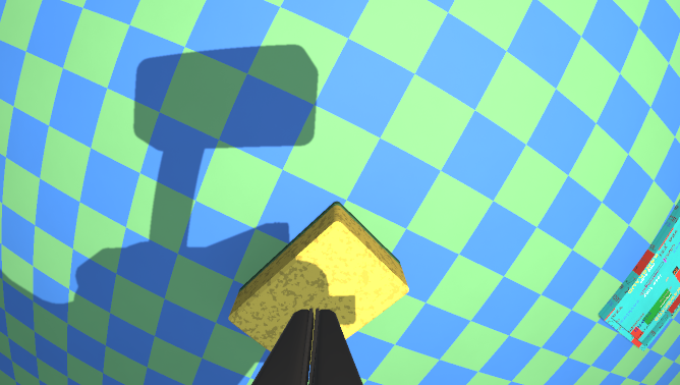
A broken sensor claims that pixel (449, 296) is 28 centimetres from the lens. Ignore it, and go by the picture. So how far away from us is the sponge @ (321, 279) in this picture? 20.1 centimetres.
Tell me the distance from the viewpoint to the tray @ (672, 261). 24.4 centimetres.
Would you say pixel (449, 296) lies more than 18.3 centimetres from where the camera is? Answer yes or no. Yes.
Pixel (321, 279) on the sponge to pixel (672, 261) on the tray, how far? 32.4 centimetres.
